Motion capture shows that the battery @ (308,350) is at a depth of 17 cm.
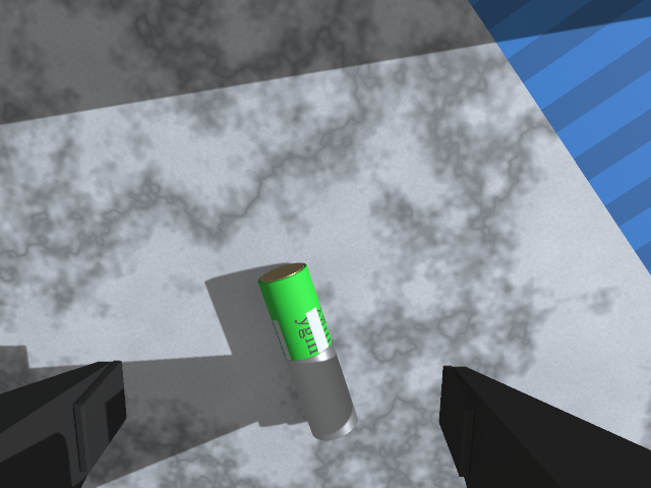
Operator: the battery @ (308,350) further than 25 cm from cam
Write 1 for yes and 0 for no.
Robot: 0
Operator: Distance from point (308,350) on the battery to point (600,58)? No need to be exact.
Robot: 14 cm
